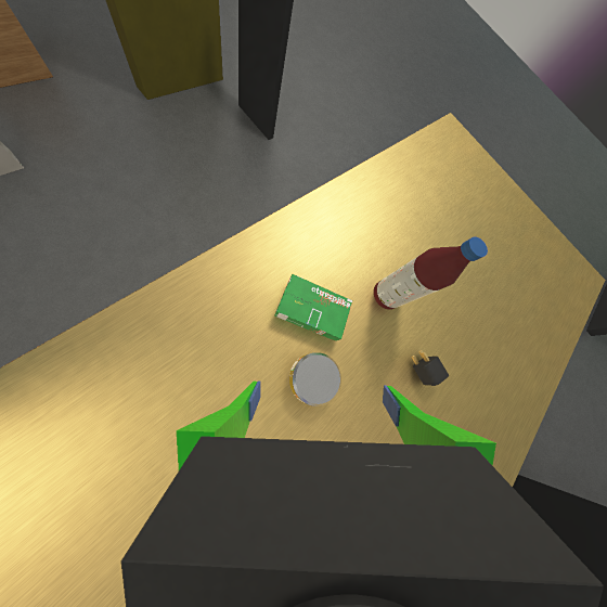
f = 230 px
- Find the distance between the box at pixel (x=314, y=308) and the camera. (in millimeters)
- around 422 mm
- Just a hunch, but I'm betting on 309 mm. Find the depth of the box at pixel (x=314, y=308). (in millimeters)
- around 422 mm
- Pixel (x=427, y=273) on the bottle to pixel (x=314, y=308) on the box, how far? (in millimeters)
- around 189 mm
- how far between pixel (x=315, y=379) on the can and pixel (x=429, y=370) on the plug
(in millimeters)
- around 222 mm
